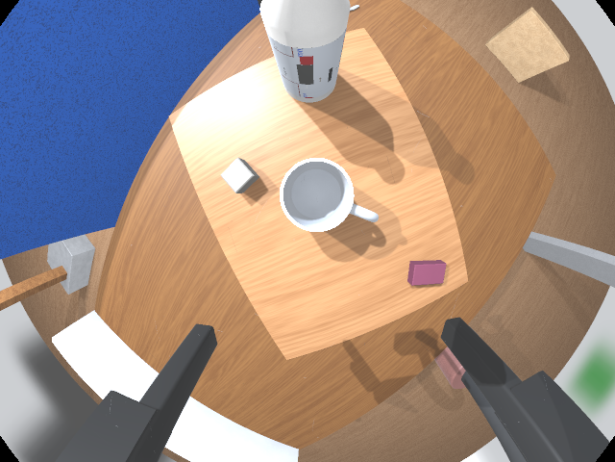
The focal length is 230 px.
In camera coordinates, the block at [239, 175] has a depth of 24.8 cm.
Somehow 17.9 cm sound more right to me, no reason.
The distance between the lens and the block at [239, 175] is 24.8 cm.
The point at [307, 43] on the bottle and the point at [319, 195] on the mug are 17.3 cm apart.
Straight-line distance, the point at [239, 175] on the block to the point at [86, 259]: 193.1 cm.
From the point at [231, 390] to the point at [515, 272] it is 188.7 cm.
